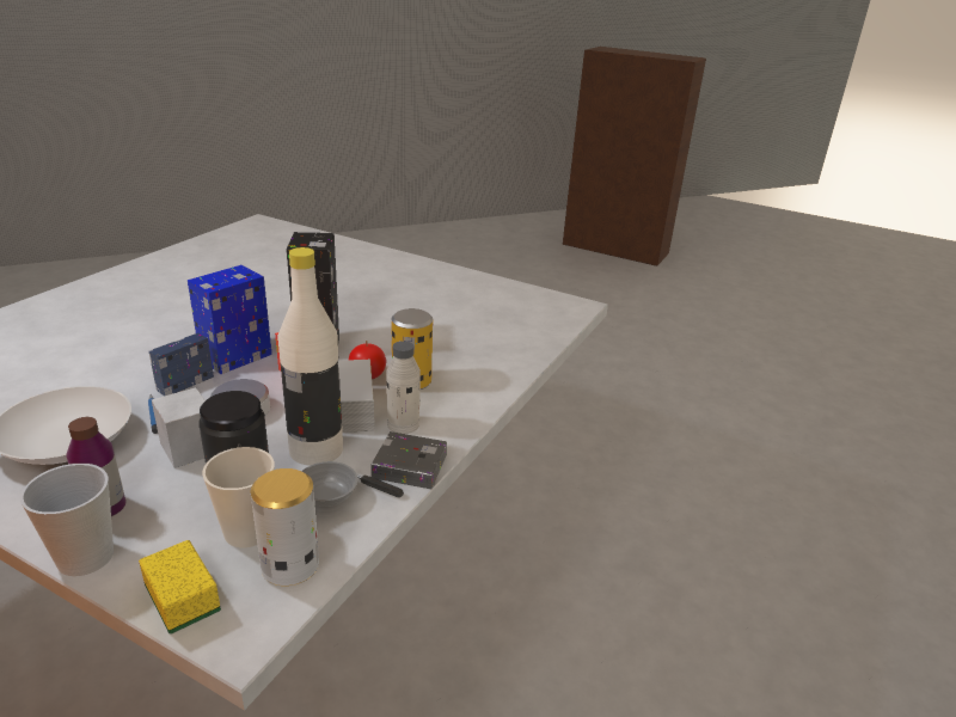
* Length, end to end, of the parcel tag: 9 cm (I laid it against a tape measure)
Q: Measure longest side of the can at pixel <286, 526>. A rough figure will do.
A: 13 cm or so.
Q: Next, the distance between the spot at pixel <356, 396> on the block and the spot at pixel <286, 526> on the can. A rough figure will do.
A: My estimate is 32 cm.
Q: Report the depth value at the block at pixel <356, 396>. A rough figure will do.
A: 107 cm or so.
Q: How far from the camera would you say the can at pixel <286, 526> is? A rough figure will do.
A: Maybe 77 cm.
